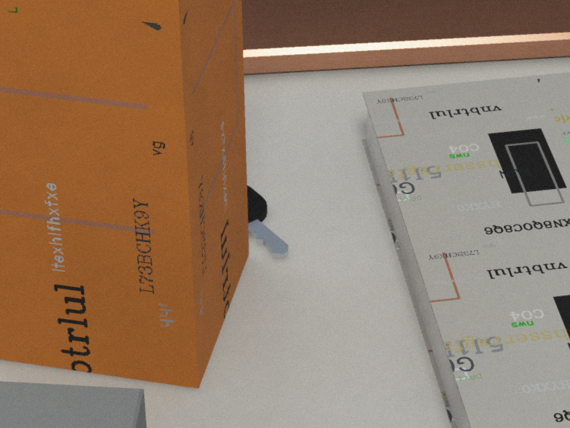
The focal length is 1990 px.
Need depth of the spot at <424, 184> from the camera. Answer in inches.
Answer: roughly 28 inches
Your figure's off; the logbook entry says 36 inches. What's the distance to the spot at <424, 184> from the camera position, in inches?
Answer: 36 inches
